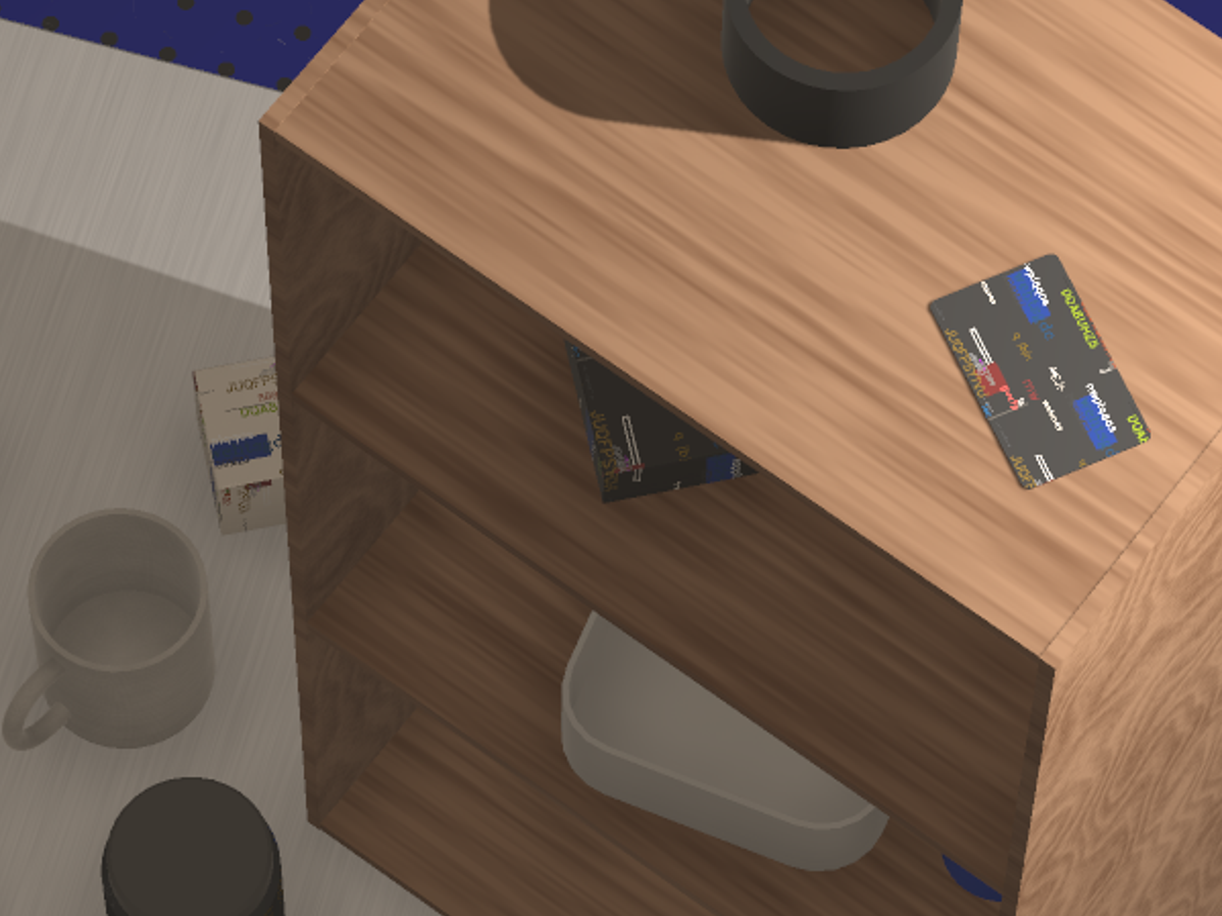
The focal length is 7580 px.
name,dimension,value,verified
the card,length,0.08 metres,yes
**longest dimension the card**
0.08 metres

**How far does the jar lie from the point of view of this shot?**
3.3 metres

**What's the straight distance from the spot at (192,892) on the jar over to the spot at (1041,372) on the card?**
0.68 metres

